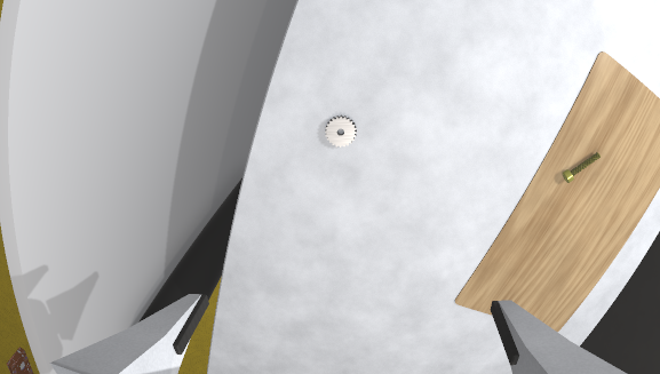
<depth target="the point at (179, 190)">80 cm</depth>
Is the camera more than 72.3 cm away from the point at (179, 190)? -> Yes.
